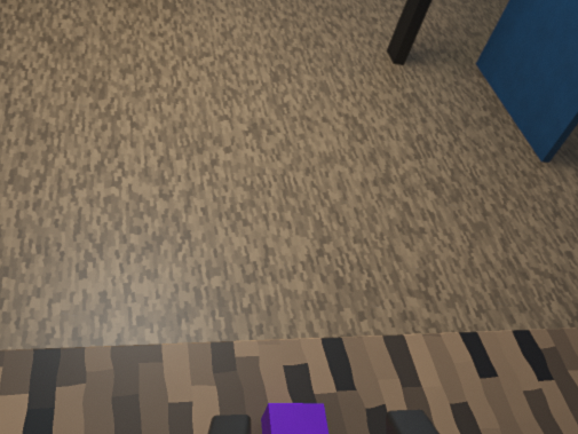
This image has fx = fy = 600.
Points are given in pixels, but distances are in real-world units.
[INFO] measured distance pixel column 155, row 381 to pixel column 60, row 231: 105.5 cm
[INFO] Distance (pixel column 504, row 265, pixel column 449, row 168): 39.9 cm
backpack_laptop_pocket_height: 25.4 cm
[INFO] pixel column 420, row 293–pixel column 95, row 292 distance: 81.1 cm
